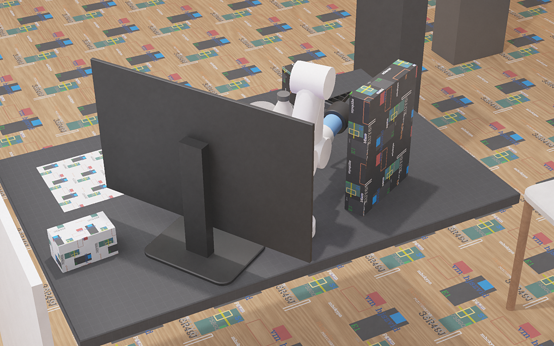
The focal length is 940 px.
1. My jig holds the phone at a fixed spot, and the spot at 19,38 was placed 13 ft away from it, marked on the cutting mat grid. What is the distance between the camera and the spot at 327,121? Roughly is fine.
6 ft
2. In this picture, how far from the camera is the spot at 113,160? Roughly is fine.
6 ft
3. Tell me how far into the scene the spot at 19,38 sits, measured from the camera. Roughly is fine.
13 ft
